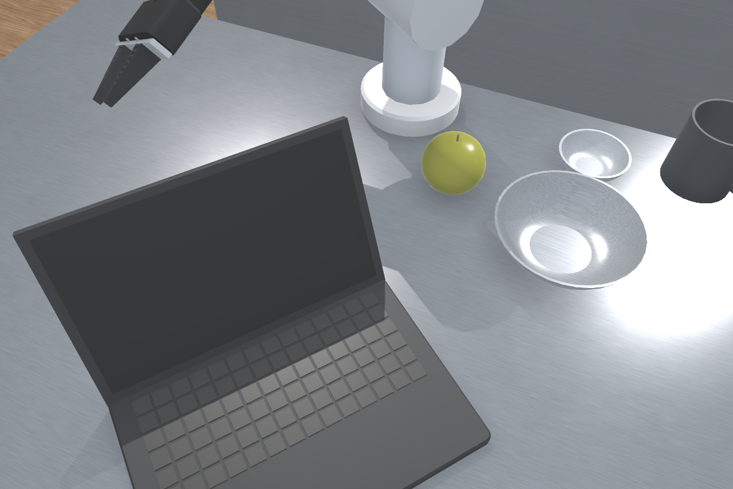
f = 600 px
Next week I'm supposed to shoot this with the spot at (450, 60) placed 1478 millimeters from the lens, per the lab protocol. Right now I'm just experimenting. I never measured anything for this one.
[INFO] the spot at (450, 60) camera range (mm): 1272
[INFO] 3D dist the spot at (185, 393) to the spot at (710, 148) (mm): 638
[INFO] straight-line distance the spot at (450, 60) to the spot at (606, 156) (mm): 571
